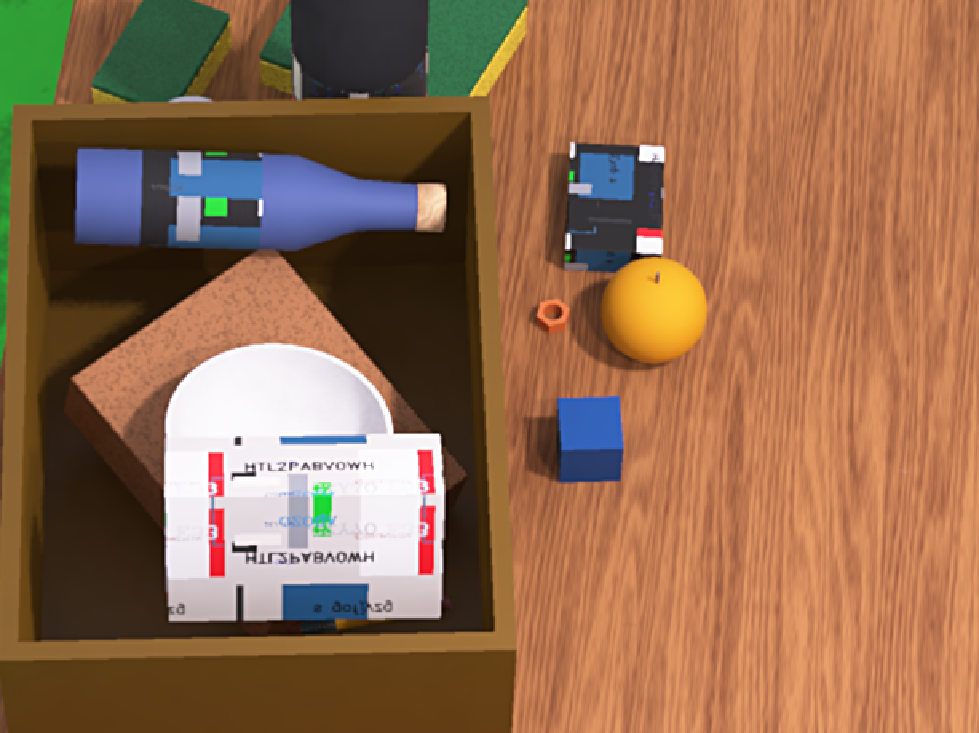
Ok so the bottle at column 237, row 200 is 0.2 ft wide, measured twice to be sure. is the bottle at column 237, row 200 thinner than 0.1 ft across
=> no
